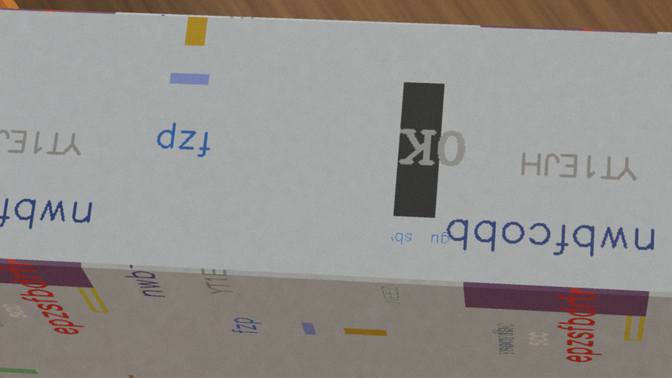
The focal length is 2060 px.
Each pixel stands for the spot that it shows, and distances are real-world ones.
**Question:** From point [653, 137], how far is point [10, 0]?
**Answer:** 338 mm.

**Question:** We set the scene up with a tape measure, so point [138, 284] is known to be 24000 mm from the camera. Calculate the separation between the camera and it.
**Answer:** I think there's been a mix-up: it looks like 432 mm, not 24000 mm.

